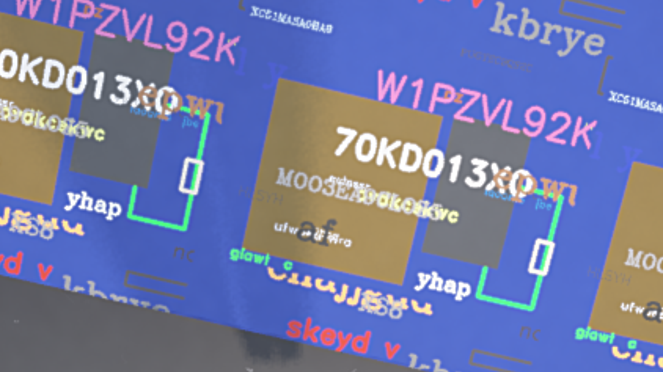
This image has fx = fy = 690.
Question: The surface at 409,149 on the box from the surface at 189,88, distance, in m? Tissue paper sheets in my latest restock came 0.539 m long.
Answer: That's roughly 0.041 metres.

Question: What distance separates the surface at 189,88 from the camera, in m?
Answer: Maybe 0.125 metres.

